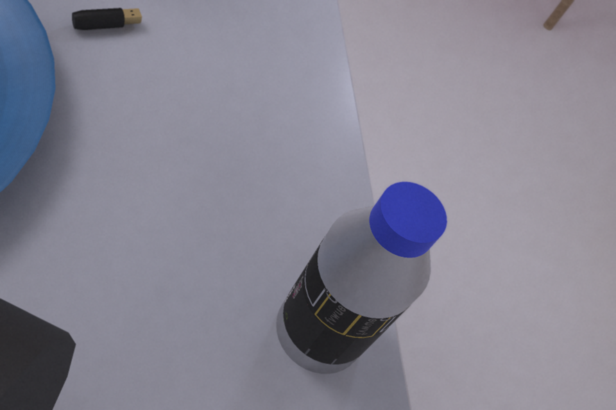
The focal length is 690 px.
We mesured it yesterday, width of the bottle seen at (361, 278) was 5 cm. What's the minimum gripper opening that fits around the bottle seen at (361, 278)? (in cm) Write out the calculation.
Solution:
Actual size ≈ 5.0 cm, as given
No estimate is needed, so the answer is 5.0 cm.
